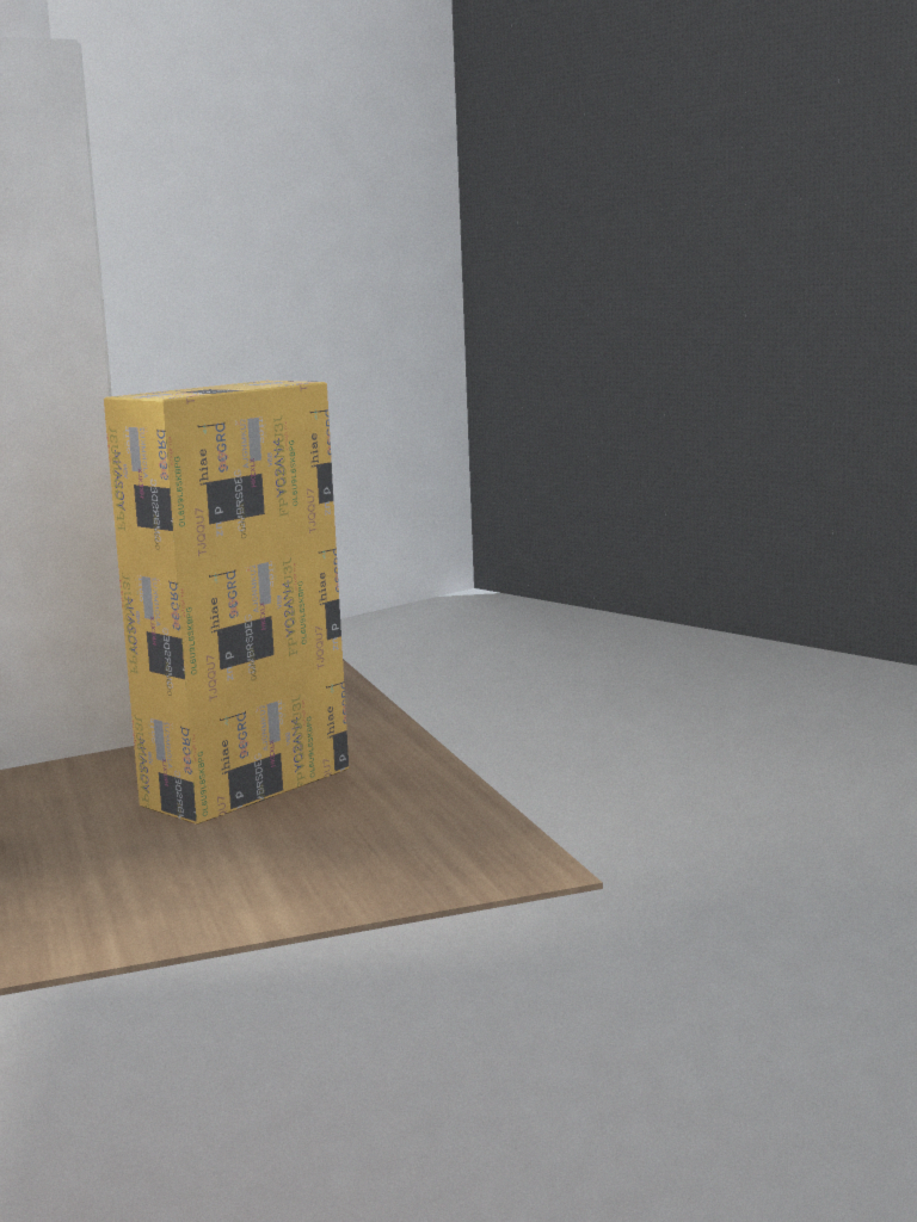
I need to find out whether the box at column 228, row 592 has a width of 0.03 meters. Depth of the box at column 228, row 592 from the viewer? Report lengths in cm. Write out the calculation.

Physical size ≈ 9.7 cm
Edges: (122, 612), (338, 592)
Apparent size = √((338 − 122)² + (612 − 592)²) = 217 px
Focal length ≈ 1540 px
Depth = focal length × physical size ÷ apparent size = 1540 × 9.7 ÷ 217 = 68.8 cm
